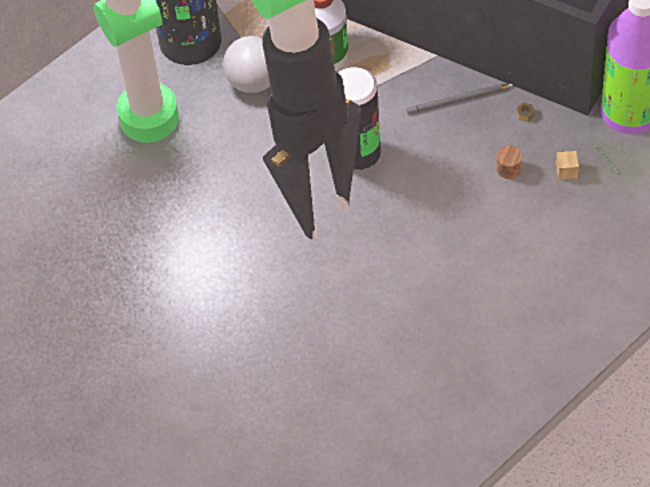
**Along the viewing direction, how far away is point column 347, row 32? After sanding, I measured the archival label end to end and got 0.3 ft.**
I'd say 8.5 ft.

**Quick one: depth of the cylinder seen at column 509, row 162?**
I'd say 8 ft.

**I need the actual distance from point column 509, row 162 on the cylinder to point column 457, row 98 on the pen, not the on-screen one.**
Straight line: 0.4 ft.

